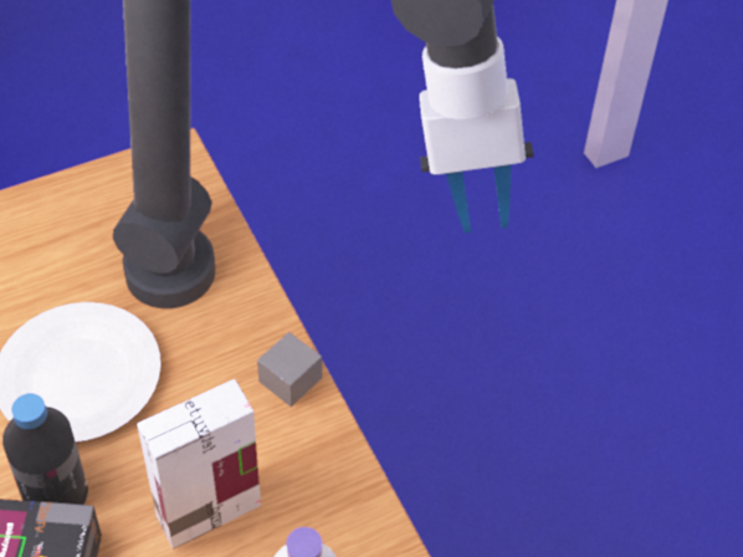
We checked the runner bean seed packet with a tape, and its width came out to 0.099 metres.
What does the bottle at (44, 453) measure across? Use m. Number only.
0.06
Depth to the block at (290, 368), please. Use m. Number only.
1.351
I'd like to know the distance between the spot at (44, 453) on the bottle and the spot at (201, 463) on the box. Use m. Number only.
0.147
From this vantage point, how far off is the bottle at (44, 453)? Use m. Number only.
1.19
